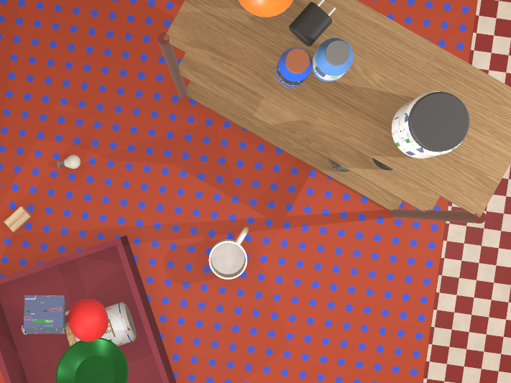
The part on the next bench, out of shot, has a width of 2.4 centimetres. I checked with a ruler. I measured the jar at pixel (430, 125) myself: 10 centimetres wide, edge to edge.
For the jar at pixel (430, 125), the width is 10 centimetres.
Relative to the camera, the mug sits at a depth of 242 centimetres.
